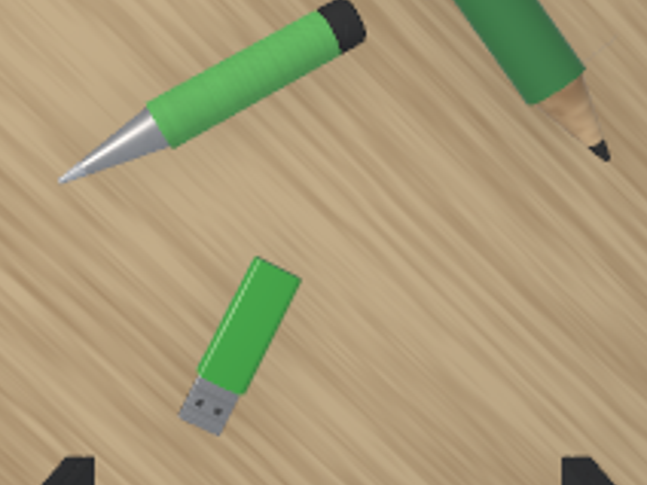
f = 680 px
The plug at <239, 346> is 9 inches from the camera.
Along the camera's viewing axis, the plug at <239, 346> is 9 inches out.
